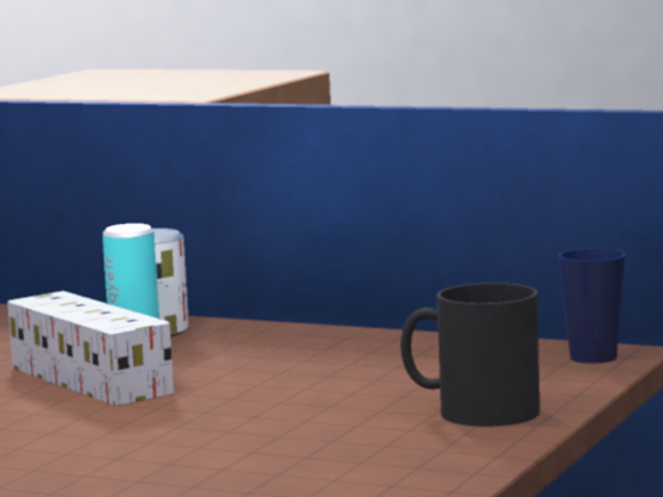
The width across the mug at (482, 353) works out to 0.4 ft.
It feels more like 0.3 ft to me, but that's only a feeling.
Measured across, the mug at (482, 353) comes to 0.4 ft.
